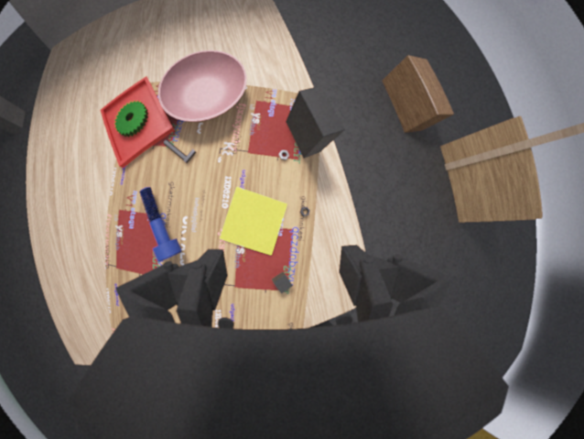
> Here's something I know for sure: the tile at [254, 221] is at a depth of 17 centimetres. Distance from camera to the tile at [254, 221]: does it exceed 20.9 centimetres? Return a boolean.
false
